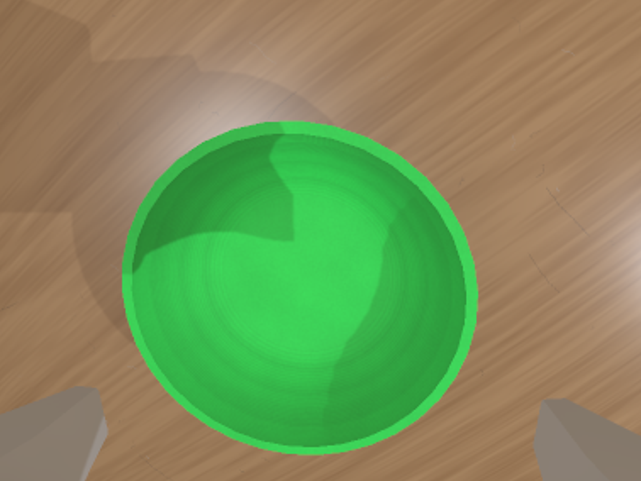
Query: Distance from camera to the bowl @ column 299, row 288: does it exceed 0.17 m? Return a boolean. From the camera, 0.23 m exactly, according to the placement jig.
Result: True
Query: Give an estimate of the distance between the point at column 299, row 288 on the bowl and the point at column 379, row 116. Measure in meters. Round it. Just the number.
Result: 0.08
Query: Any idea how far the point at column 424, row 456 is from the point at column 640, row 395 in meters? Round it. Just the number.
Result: 0.11
